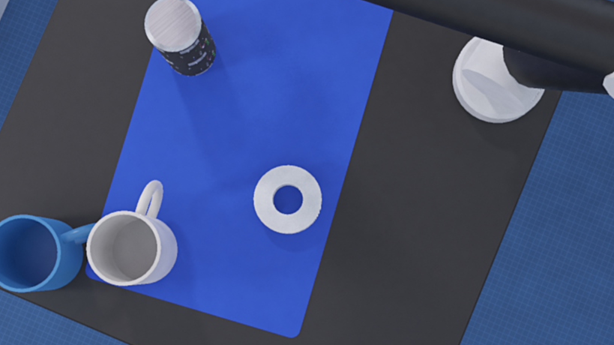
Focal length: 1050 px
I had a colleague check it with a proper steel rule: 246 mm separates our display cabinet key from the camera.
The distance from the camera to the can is 974 mm.
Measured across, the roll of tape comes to 69 mm.
